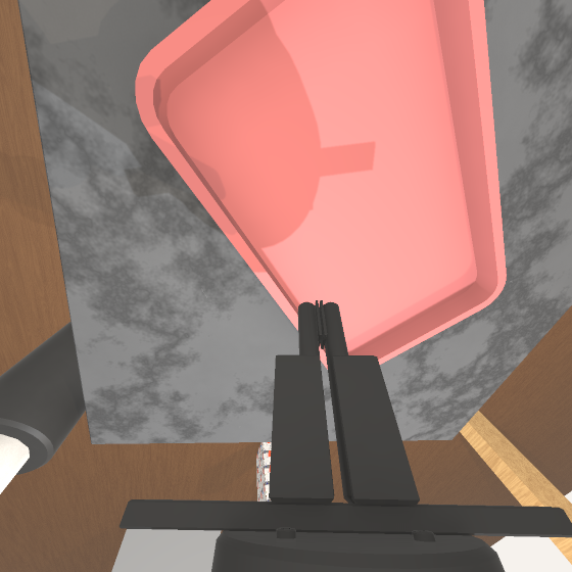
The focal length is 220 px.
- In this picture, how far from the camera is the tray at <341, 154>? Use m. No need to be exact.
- 0.15 metres
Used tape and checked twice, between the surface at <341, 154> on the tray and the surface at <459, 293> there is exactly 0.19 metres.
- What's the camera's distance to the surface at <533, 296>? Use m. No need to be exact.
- 0.25 metres
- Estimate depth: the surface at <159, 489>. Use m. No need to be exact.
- 1.38 metres
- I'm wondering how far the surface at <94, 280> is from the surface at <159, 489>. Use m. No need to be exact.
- 1.9 metres
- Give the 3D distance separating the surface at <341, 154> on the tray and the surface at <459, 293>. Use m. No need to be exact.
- 0.19 metres
